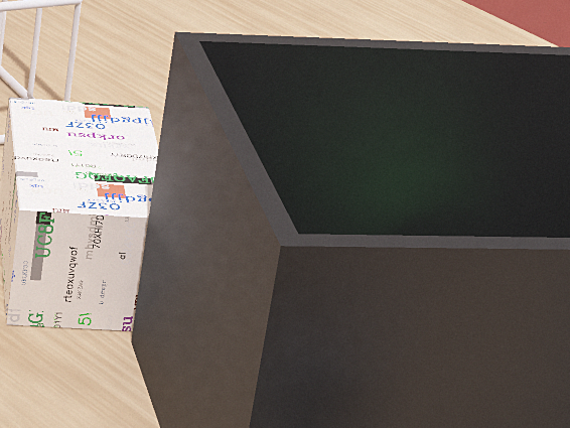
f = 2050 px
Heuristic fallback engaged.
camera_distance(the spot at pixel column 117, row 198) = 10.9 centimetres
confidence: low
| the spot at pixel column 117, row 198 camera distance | 101.6 centimetres. |
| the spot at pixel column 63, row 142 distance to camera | 106.2 centimetres. |
